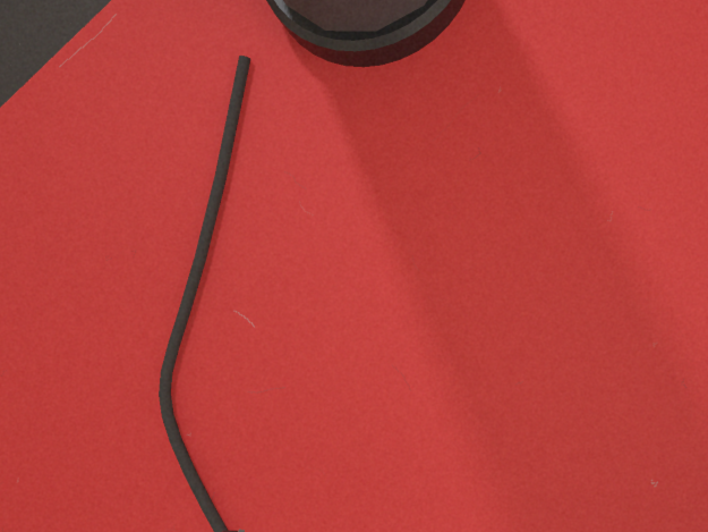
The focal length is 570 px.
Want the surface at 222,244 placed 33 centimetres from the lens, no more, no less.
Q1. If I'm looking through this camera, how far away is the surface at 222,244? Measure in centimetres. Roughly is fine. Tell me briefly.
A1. Along the camera's viewing axis, the surface at 222,244 is 25 centimetres out.

